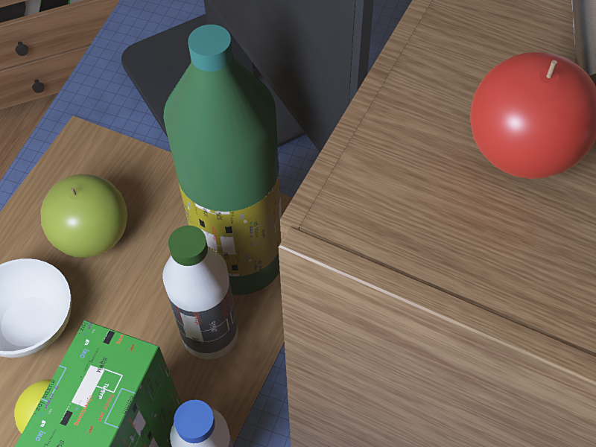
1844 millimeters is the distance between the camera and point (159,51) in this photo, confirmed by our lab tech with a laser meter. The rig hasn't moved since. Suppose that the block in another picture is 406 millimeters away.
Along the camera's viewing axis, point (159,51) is 1844 millimeters out.
